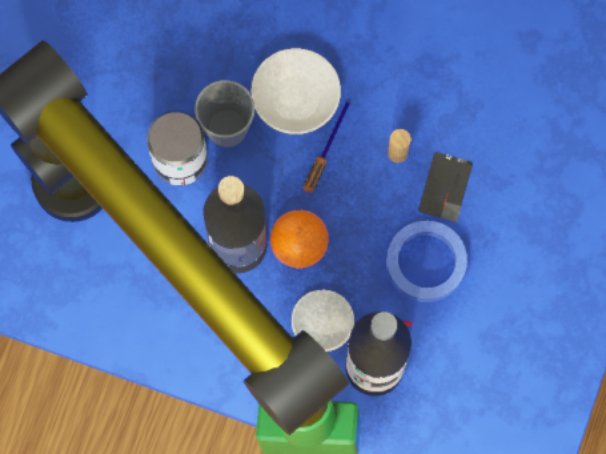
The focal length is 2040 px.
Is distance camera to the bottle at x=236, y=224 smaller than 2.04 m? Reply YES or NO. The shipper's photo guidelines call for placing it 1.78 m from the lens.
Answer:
NO.
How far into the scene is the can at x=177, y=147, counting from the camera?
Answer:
2.61 m.
